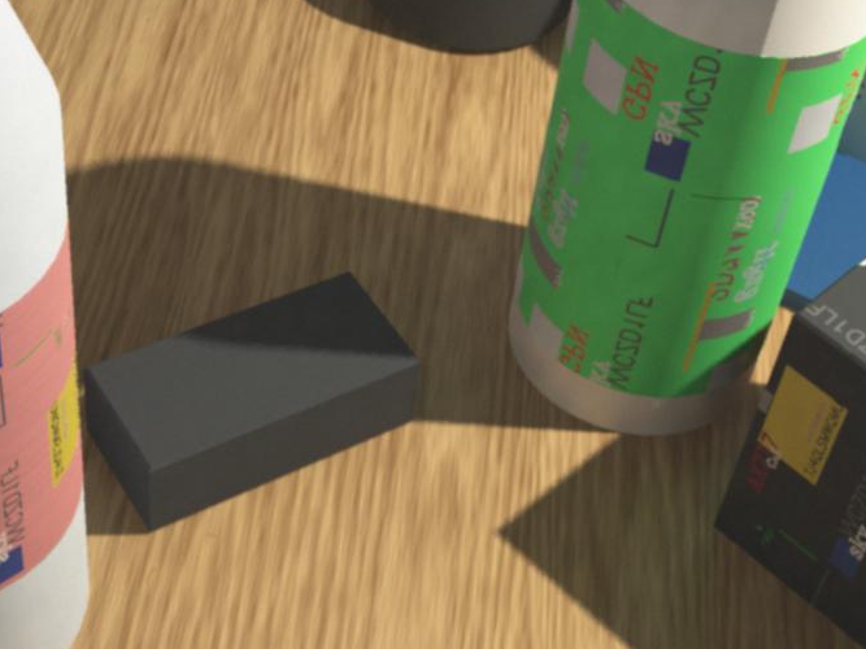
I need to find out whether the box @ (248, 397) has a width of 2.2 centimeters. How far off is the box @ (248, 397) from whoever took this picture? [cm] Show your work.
Real size ≈ 4.0 cm
Opposite edges: (220, 318), (286, 474)
Apparent size = √((286 - 220)² + (474 - 318)²) = 169 px
Focal length ≈ 1720 px
Depth = focal length × real size / apparent size = 1720 × 4.0 / 169 = 40.7 cm
